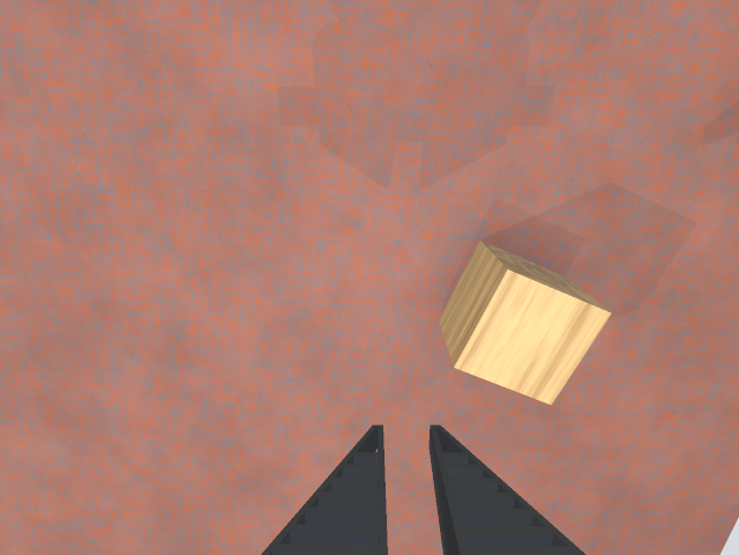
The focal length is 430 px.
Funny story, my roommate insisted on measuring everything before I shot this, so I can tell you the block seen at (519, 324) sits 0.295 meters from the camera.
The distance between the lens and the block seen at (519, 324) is 0.295 meters.
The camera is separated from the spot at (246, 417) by 0.417 meters.
